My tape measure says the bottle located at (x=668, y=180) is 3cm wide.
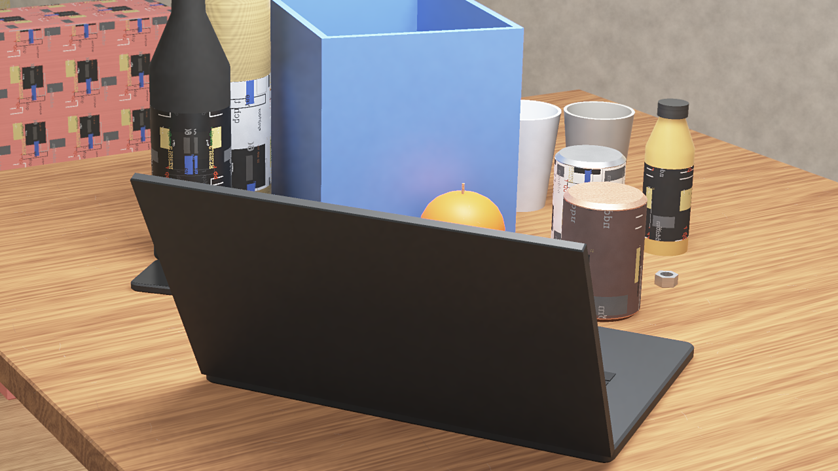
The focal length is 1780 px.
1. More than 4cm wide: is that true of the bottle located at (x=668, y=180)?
nope
